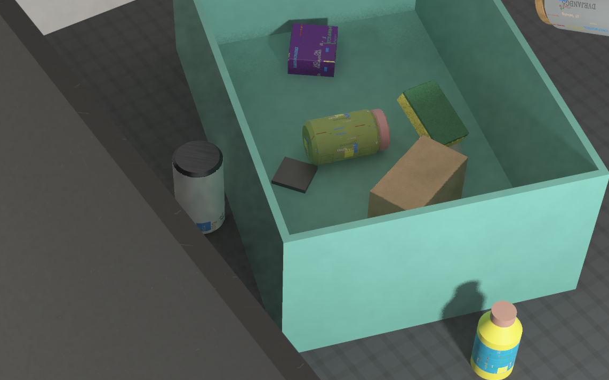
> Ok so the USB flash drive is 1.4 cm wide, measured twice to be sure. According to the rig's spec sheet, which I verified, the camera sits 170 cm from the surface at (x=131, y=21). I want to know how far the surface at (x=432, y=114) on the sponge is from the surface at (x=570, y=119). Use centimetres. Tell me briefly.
Straight line: 21 centimeters.
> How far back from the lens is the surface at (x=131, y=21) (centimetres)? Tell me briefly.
Using the given value, 170 centimeters.
